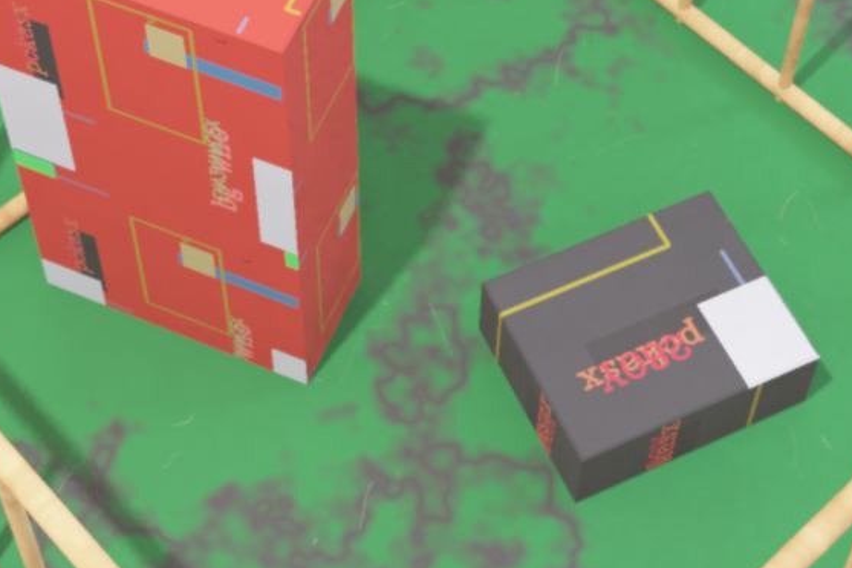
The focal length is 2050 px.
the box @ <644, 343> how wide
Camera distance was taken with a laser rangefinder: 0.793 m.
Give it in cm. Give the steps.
Depth ≈ 79.3 cm (your figure)
Edges: (518, 397), (771, 285)
Size in the image = √((771 − 518)² + (397 − 285)²) = 277 px
Physical size = depth × size in the image ÷ focal length = 79.3 × 277 ÷ 2050 = 10.7 cm
